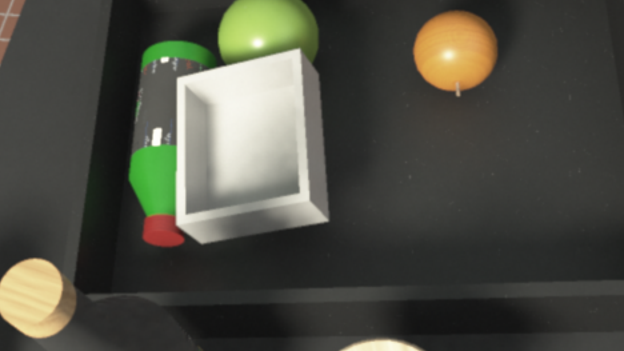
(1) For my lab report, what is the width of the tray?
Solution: 4 inches
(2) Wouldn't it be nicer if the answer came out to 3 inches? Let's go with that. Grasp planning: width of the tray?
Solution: 4 inches
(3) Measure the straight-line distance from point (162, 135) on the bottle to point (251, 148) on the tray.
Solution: 3 inches
